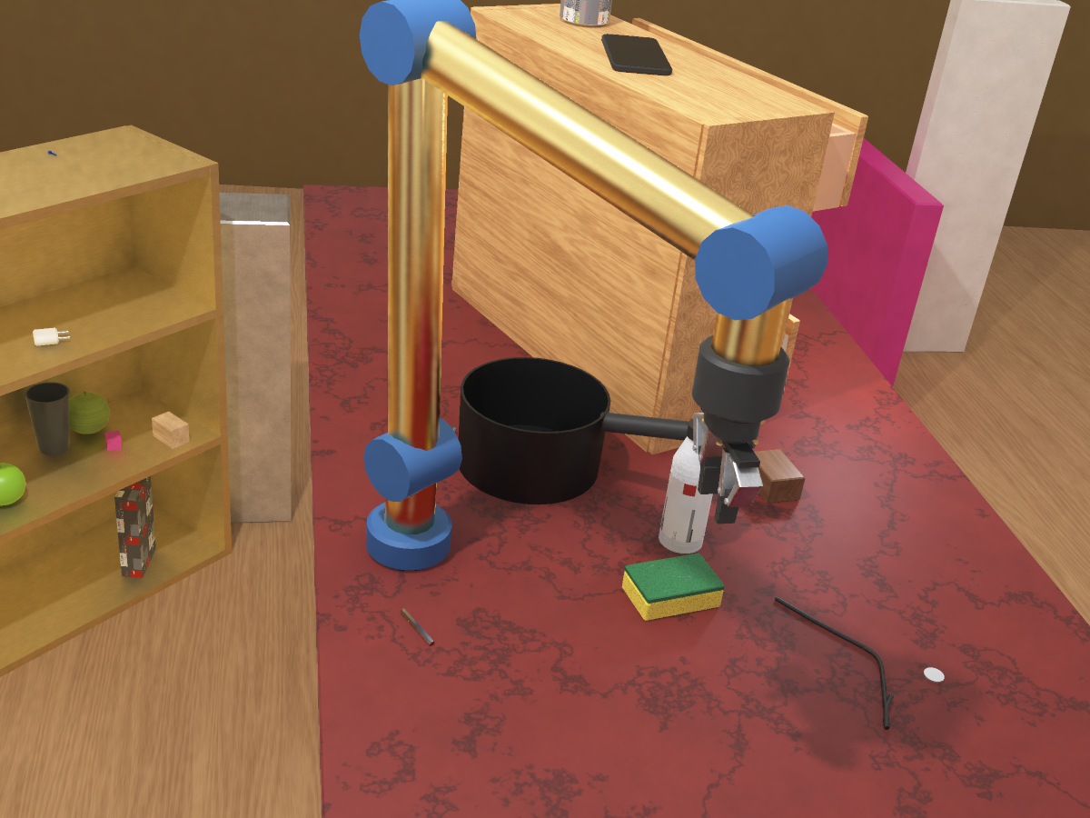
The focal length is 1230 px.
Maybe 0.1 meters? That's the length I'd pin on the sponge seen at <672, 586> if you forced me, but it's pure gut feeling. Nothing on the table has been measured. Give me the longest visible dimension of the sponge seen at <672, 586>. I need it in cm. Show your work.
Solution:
Depth ~ 123.0 cm
Edges: (627, 594), (717, 578)
Size in pixels = sqrt((717 - 627)**2 + (594 - 578)**2) = 91 px
Actual size = depth * size in pixels / focal length = 123.0 * 91 / 1230 = 9.1 cm
